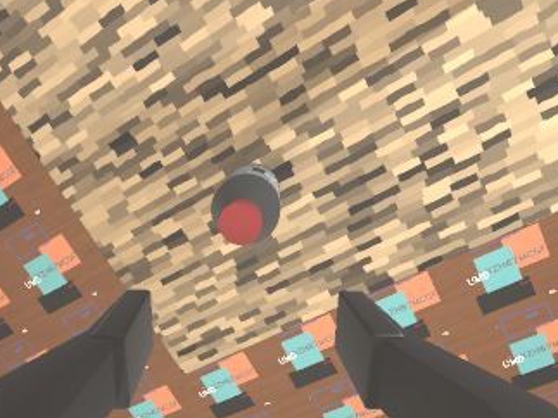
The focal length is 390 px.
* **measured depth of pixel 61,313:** 135.6 cm
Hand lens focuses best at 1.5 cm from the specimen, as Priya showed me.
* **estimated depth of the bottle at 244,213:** 26.7 cm
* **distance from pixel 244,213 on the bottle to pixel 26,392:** 20.1 cm
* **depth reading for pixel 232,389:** 142.2 cm
